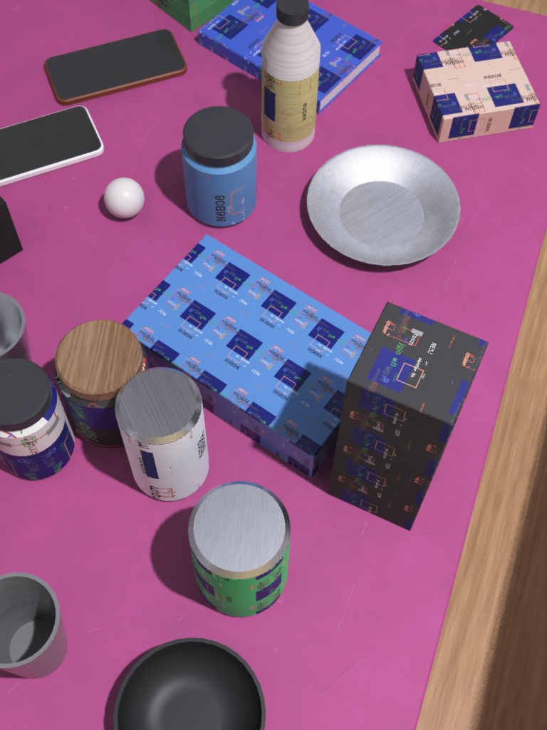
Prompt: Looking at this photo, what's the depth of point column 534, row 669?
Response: Estimated at 1.371 m.

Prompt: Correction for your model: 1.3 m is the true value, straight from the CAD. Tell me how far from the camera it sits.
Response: According to the information above, 1.3 m.

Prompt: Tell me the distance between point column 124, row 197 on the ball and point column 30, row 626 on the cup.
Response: Straight line: 0.389 m.

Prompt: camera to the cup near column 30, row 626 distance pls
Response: The depth is 0.71 m.

